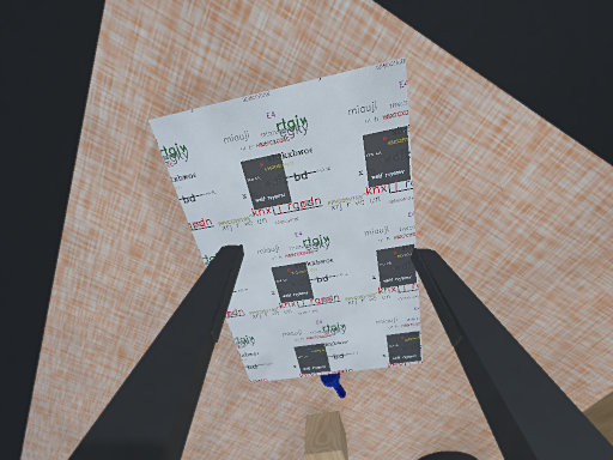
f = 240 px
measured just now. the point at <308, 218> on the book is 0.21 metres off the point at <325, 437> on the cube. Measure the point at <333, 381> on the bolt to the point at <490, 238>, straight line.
0.166 metres
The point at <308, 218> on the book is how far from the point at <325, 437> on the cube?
0.21 metres
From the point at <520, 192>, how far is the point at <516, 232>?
0.03 metres
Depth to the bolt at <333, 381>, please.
0.207 metres
